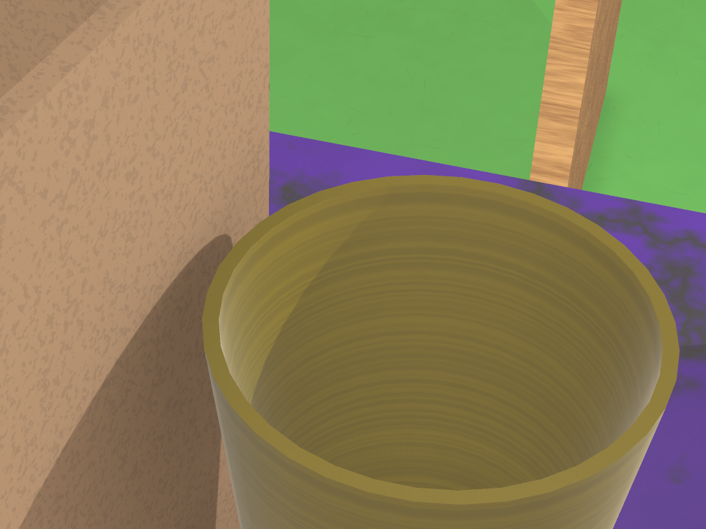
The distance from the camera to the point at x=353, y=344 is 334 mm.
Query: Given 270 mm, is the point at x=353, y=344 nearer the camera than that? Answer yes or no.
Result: no
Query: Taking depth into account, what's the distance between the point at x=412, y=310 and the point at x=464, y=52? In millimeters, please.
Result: about 1949 mm
